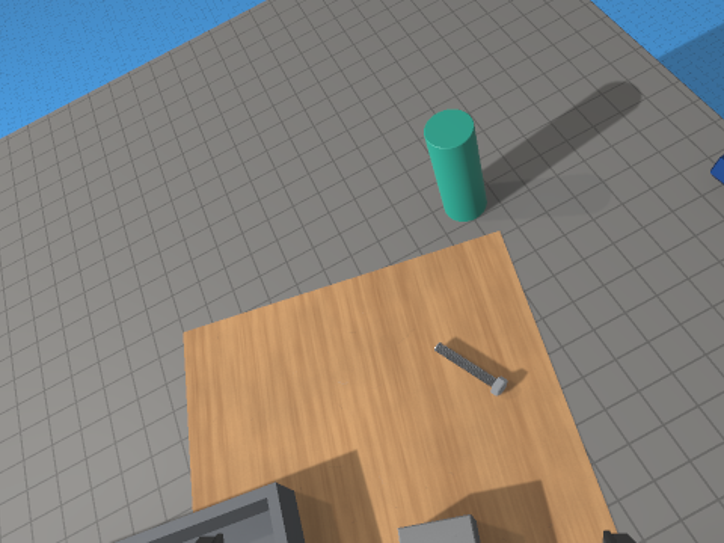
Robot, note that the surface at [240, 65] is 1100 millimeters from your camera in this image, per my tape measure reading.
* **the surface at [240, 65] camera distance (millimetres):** 1100
